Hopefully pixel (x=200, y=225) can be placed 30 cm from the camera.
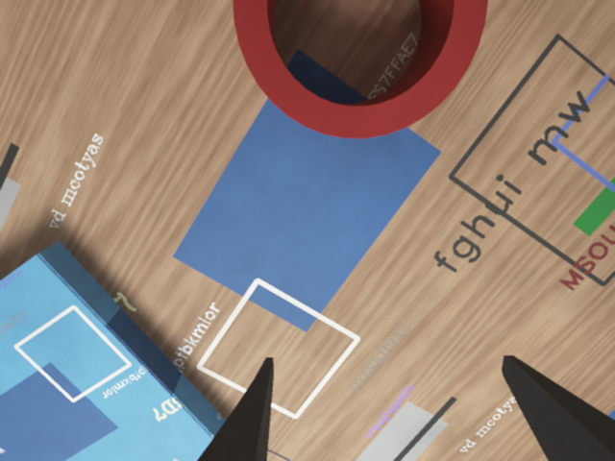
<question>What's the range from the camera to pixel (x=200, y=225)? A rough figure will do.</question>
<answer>24 cm</answer>
